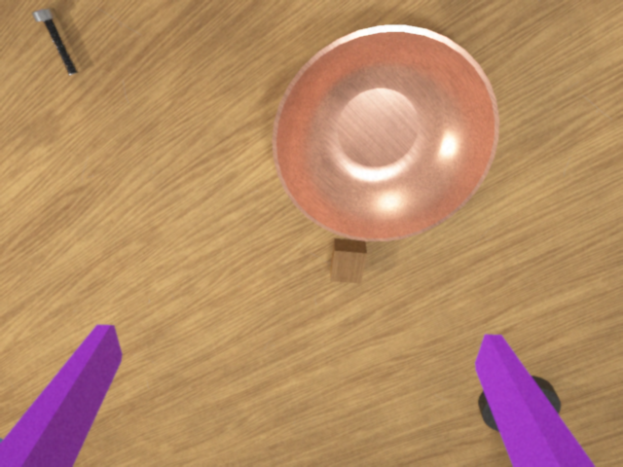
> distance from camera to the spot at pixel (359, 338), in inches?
18.3
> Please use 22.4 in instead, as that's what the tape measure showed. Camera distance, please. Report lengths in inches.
22.4
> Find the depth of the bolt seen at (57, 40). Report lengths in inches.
14.4
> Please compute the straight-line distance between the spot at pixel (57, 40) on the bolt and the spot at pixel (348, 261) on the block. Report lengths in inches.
13.6
